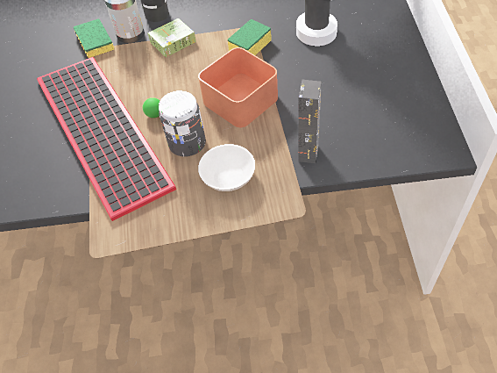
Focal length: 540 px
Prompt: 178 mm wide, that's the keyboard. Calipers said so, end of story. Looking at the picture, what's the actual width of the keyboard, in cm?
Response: Based on your figure, 17.8 cm.

